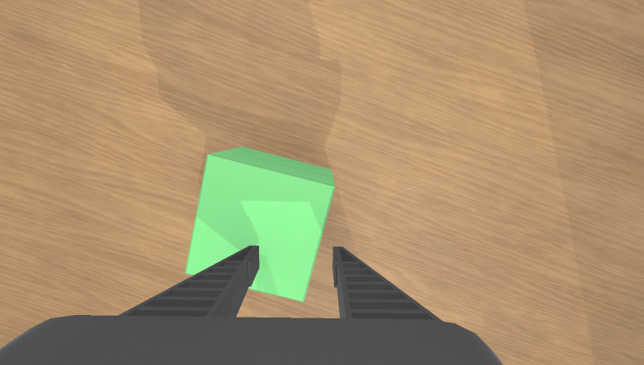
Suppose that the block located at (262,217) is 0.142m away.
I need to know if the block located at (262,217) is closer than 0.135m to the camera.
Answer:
no
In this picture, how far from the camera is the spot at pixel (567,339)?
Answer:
0.223m
